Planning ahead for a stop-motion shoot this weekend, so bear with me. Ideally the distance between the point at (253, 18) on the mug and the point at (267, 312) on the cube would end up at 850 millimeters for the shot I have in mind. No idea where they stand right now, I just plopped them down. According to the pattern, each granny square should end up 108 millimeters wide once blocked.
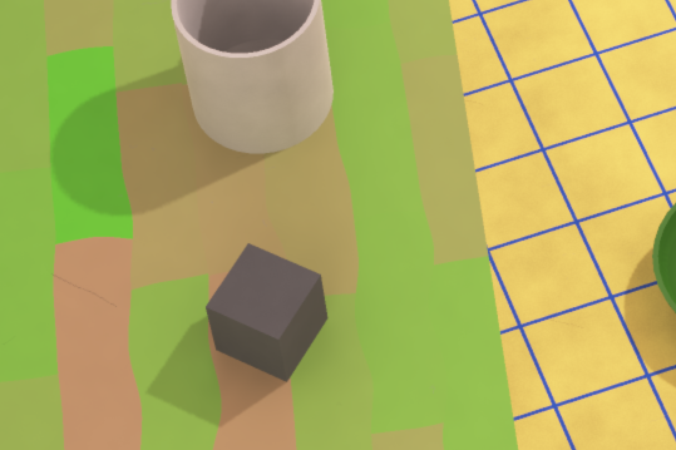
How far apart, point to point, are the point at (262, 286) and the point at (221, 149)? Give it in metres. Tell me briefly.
Roughly 0.13 m in a straight line.
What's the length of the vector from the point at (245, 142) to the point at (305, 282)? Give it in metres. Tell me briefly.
The distance is about 0.13 m.
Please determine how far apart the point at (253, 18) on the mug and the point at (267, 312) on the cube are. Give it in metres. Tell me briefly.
Estimated: 0.21 m.
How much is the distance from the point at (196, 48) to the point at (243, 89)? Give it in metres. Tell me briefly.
My estimate is 0.04 m.
